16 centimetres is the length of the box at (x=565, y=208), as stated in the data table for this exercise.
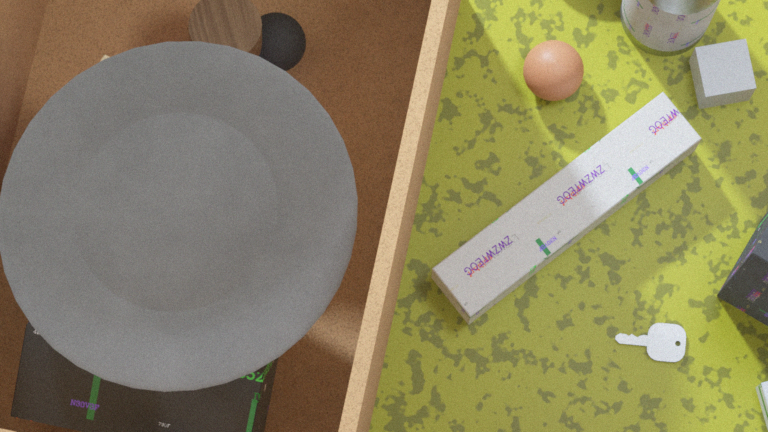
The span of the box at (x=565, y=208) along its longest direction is 16 centimetres.
